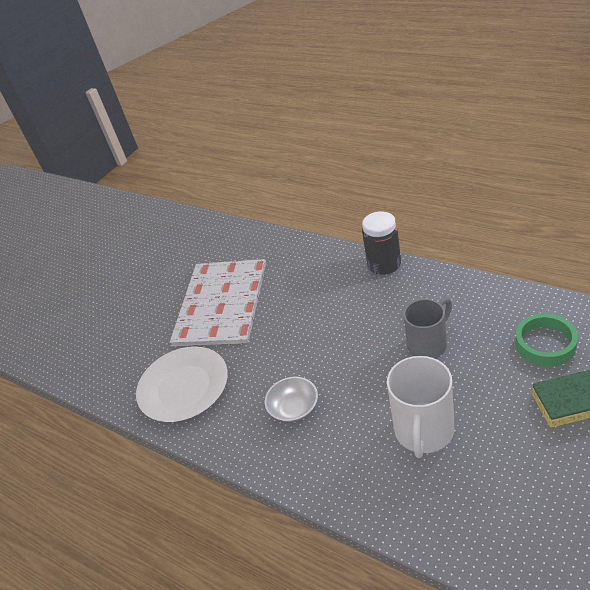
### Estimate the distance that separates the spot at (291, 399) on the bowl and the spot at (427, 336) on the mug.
0.245 meters

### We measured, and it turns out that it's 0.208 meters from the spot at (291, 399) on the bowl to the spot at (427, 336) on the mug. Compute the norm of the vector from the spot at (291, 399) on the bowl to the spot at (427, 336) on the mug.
0.208 meters

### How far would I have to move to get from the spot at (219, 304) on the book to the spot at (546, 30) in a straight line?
2.53 meters

